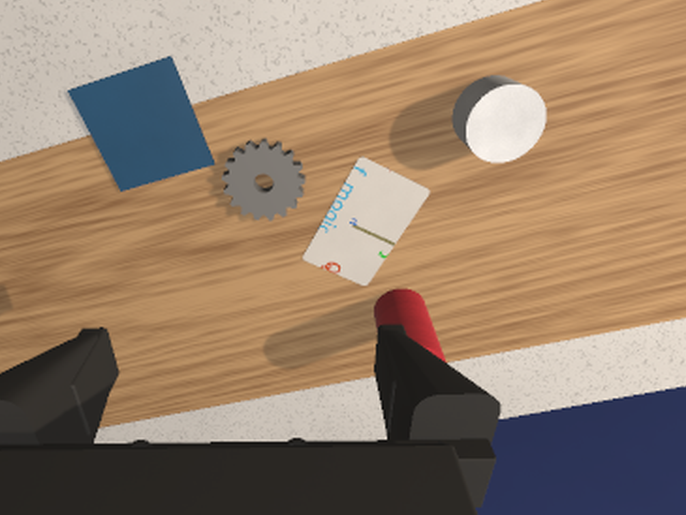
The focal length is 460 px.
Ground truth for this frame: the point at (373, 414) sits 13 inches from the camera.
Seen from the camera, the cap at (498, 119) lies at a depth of 8 inches.
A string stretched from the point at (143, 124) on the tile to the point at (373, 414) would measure 10 inches.
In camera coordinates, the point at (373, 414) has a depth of 13 inches.
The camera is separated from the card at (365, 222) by 10 inches.
